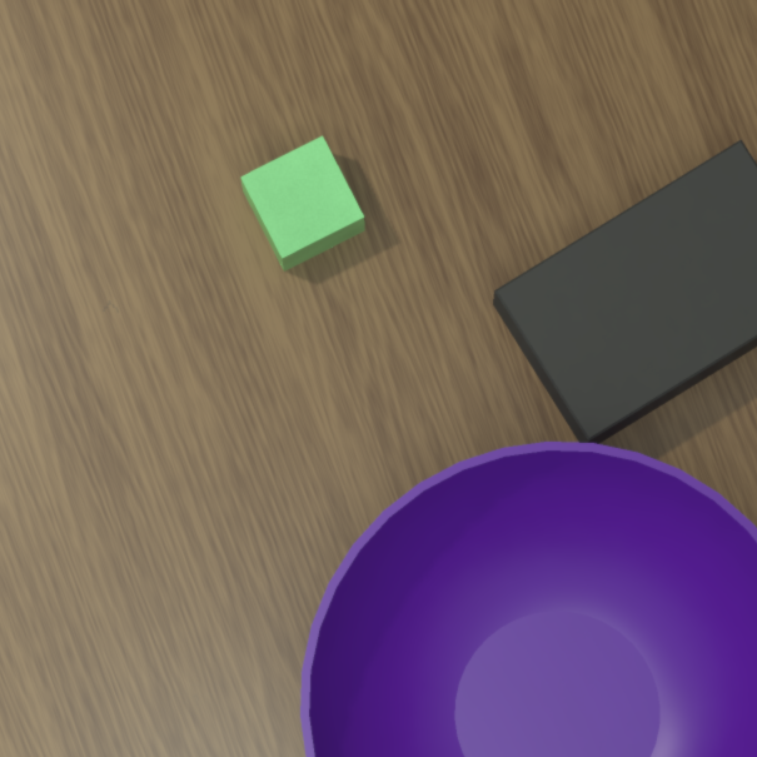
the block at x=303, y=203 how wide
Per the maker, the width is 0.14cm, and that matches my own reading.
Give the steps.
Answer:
0.14cm can't be right, so I'll go by the picture.
Depth ≈ 192.3 cm
Edges: (261, 224), (346, 182)
Apparent span = sqrt((346 - 261)^2 + (224 - 182)^2) = 95 px
Focal length ≈ 5570 px
Actual span = depth * apparent span / focal length = 192.3 * 95 / 5570 = 3.3 cm
